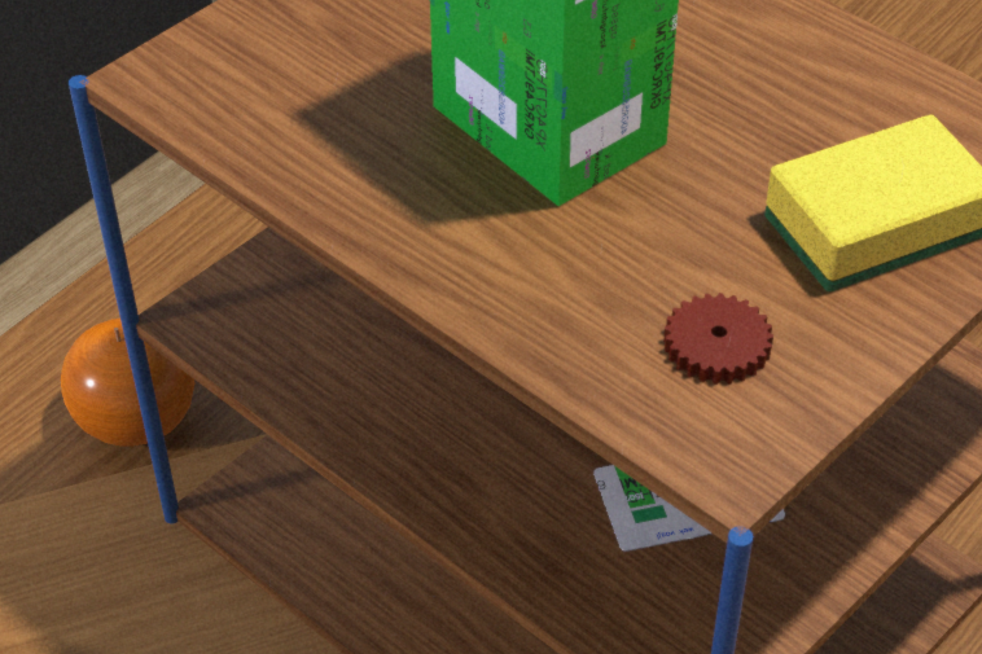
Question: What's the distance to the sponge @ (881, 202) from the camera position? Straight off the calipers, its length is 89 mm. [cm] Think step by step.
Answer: True span ≈ 8.9 cm (from the question)
Edges: (782, 236), (979, 165)
Apparent span = √((979 - 782)² + (236 - 165)²) = 209 px
Focal length ≈ 1930 px
Depth = focal length × true span / apparent span = 1930 × 8.9 / 209 = 82.2 cm
